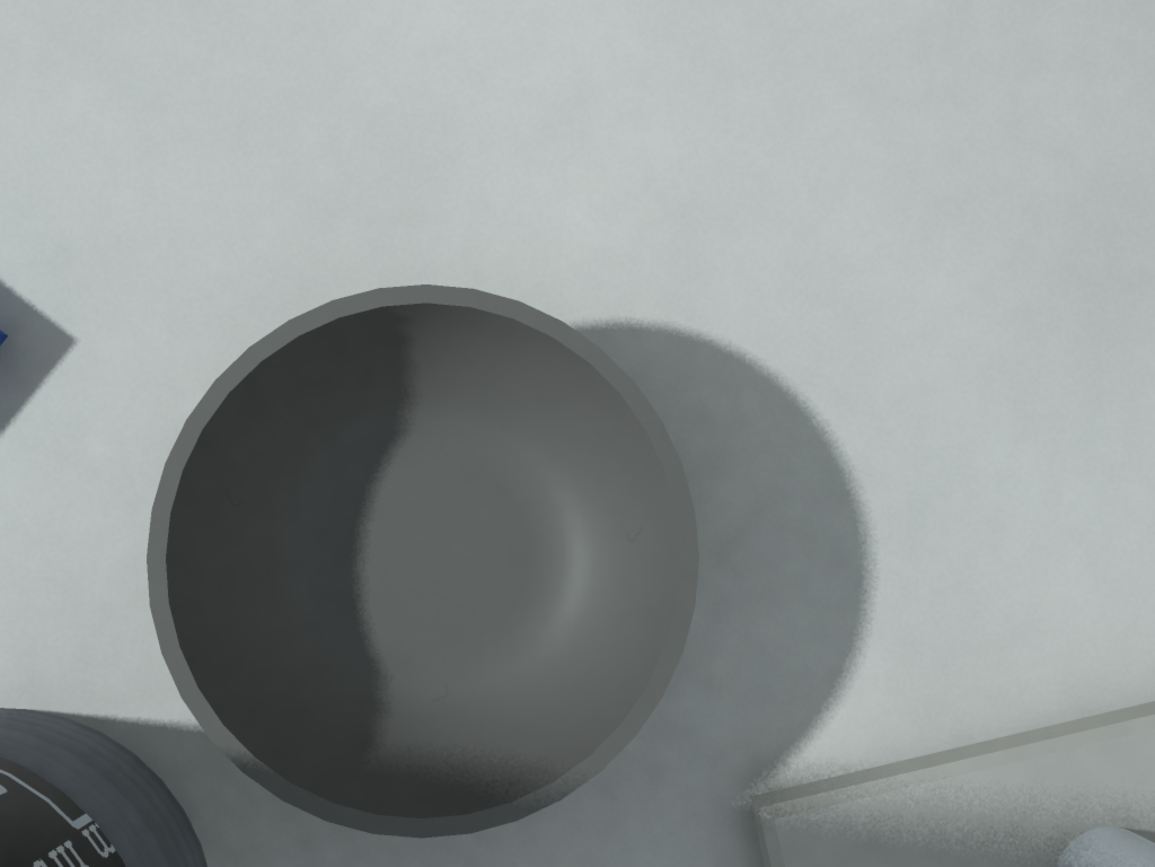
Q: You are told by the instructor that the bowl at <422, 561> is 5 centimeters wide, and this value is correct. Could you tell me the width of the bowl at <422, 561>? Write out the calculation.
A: Actual span ~ 5.0 cm (from the question)
There's nothing to calculate: the width is 5.0 cm.
